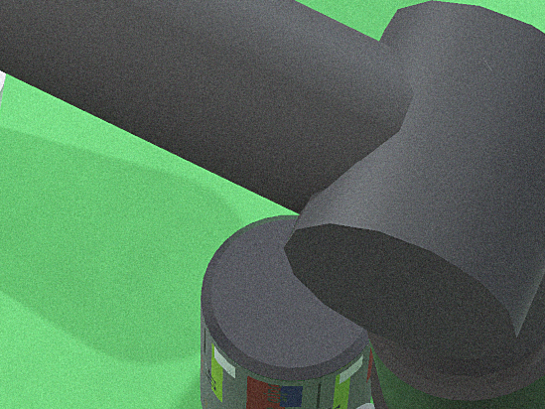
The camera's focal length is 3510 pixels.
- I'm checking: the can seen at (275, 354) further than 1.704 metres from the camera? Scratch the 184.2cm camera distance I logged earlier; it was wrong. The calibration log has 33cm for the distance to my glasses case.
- No.
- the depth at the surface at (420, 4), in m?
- The range from the camera to the surface at (420, 4) is 1.013 metres.
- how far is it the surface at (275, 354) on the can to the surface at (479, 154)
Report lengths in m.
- The direct distance between the surface at (275, 354) on the can and the surface at (479, 154) works out to 0.443 metres.
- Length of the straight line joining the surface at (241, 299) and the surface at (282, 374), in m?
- The surface at (241, 299) and the surface at (282, 374) are 0.036 metres apart.
